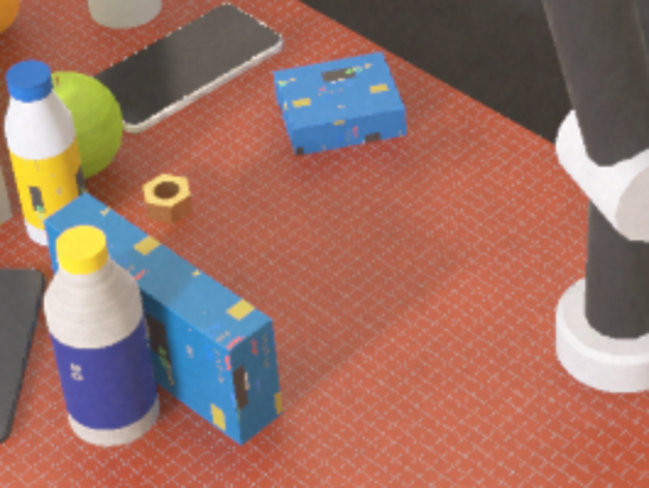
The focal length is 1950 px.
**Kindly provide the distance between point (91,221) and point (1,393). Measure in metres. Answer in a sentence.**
It's about 0.128 m.

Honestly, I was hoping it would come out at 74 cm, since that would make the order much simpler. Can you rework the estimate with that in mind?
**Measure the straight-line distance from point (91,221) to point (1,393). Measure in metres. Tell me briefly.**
Just about 0.128 m.

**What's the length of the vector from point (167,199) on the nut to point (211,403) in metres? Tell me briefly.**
0.211 m

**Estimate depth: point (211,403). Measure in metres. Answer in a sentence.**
The depth is 1.275 m.

